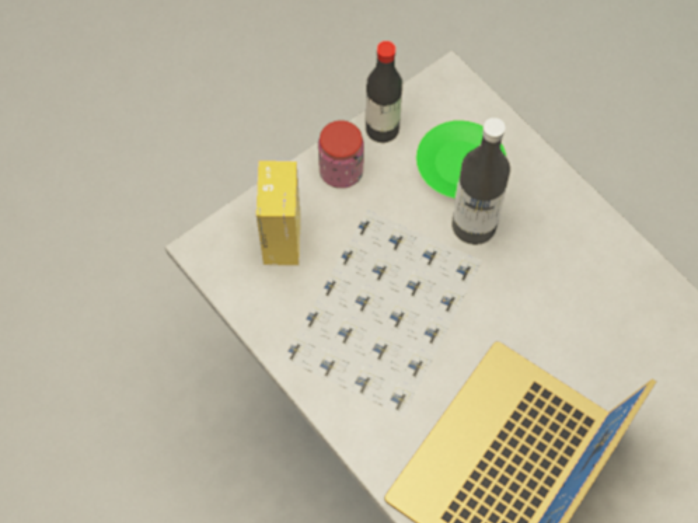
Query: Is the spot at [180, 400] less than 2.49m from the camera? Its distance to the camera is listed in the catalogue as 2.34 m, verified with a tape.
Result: yes
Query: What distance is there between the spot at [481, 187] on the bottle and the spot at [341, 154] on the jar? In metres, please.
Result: 0.23m
